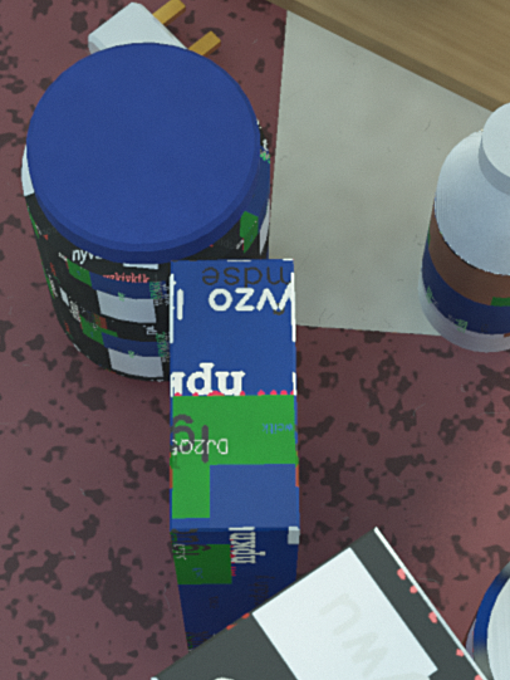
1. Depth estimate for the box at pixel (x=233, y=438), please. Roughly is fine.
The camera is 22 in from the box at pixel (x=233, y=438).
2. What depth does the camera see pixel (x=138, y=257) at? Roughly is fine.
25 in, roughly.
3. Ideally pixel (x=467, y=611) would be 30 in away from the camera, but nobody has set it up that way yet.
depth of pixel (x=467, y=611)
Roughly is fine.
28 in or so.
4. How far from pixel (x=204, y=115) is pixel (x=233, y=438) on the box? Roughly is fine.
About 6 in, straight-line.
